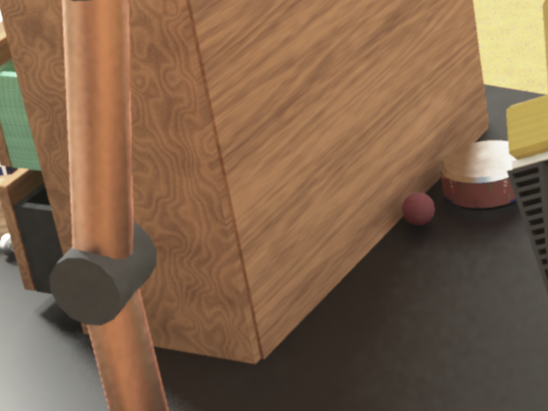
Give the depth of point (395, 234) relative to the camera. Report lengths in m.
1.61 metres
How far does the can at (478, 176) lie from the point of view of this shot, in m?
1.61 metres
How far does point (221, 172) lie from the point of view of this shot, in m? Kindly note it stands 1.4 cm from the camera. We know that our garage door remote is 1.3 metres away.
About 1.38 metres, going by the photo. Is 1.4 cm a typo?
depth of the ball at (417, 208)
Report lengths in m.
1.6 metres
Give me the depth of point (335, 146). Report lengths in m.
1.52 metres
